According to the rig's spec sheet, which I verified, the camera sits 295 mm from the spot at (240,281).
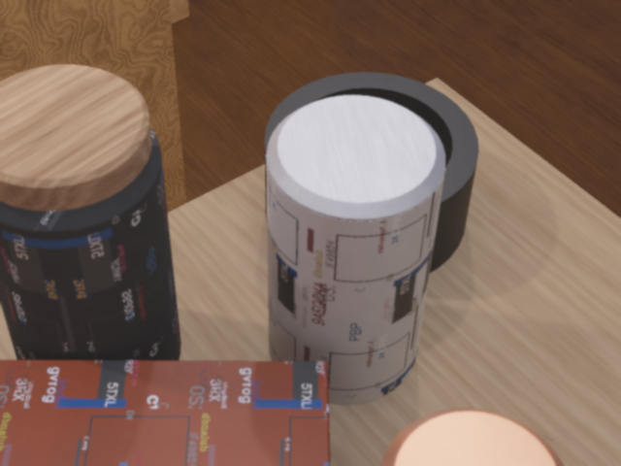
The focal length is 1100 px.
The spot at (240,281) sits 295 mm from the camera.
